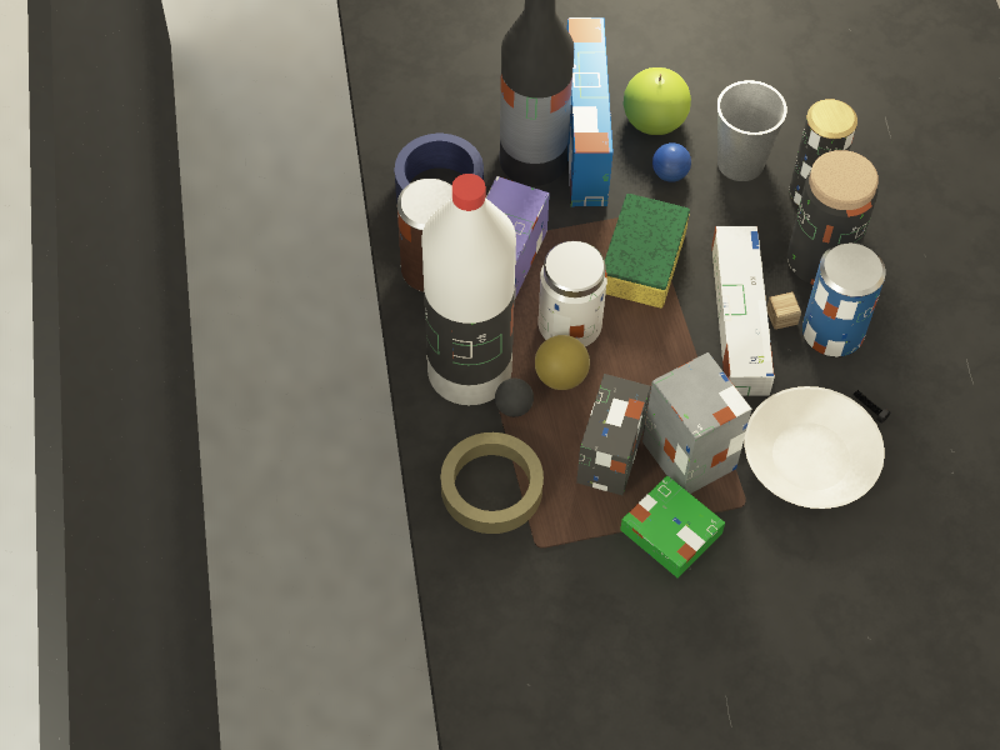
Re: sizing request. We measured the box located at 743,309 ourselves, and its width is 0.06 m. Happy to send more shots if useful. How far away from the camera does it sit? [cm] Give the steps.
Physical size ≈ 6.0 cm (given)
Edges: (718, 313), (765, 308)
Size in the image = sqrt((765 - 718)^2 + (313 - 308)^2) = 47 px
Focal length ≈ 1790 px
Distance = focal length * physical size / size in the image = 1790 * 6.0 / 47 = 228.5 cm
